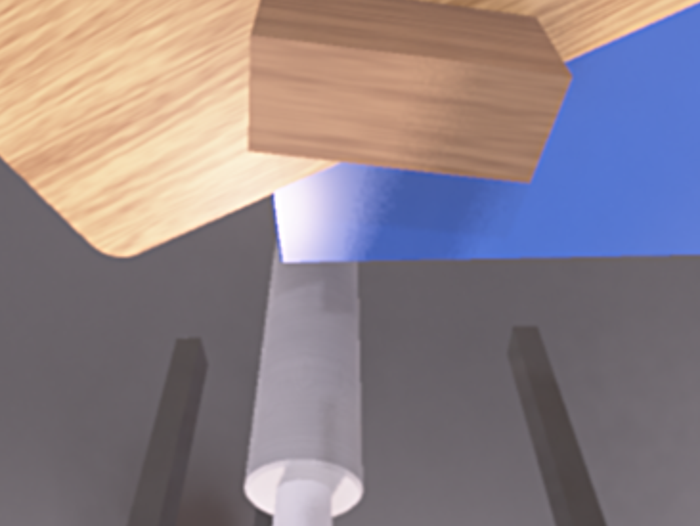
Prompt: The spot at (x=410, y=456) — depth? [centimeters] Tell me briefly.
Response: Somewhere near 189.7 cm.

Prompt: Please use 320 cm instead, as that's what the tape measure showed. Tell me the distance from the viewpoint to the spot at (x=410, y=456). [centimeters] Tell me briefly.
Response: It's 320 cm, as stated.

